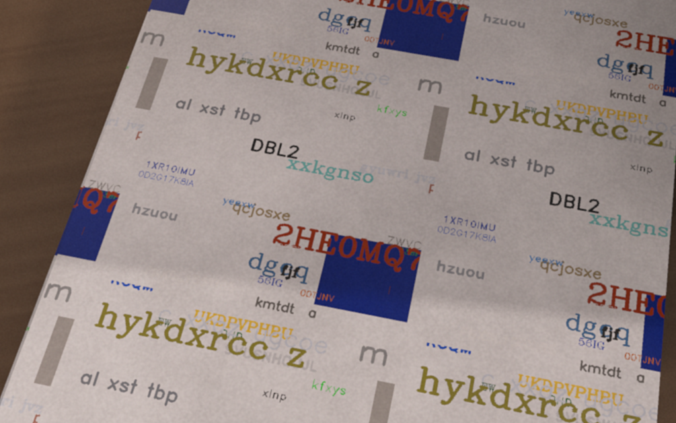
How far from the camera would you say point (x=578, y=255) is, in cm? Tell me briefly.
Point (x=578, y=255) sits 23.6 cm from the camera.
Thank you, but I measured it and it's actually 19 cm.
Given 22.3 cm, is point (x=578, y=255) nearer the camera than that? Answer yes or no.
Yes.
